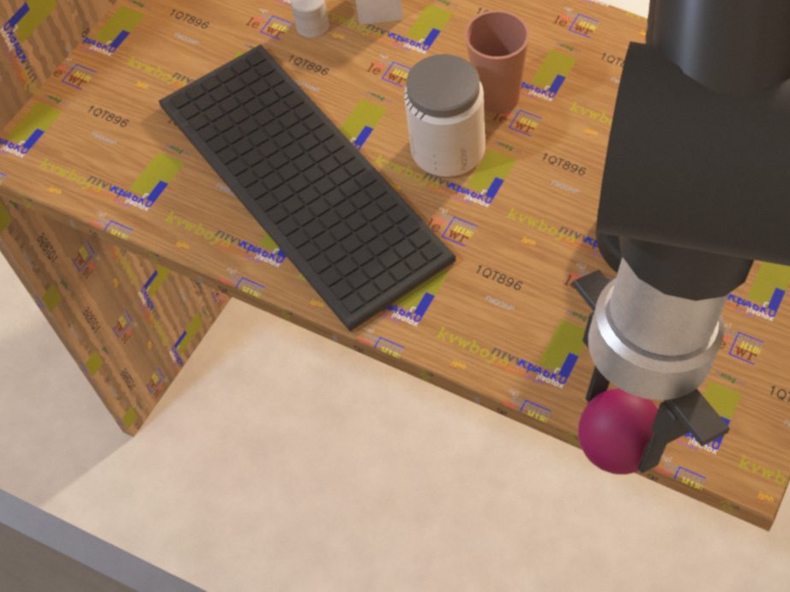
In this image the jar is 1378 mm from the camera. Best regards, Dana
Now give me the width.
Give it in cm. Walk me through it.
Distance from the camera = 137.8 cm, as given
Edges: (408, 119), (482, 110)
Size in pixels = sqrt((482 - 408)^2 + (119 - 110)^2) = 75 px
Focal length ≈ 1220 px
True size = distance from the camera * size in pixels / focal length = 137.8 * 75 / 1220 = 8.5 cm
